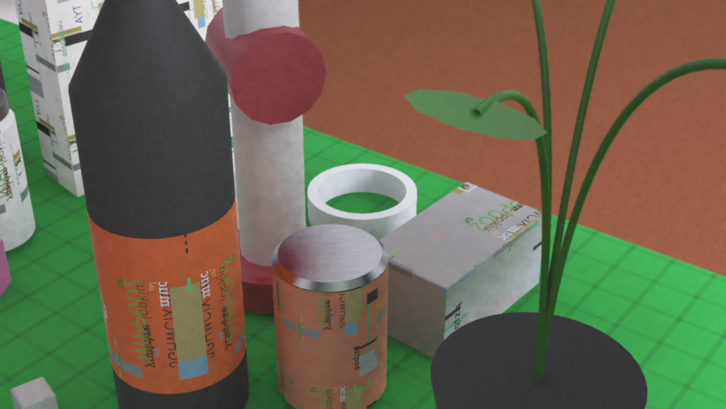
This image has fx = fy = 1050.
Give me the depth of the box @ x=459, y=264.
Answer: 732 mm
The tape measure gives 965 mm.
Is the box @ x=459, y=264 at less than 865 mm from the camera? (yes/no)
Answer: no
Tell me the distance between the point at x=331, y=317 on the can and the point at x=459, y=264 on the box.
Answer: 165 mm
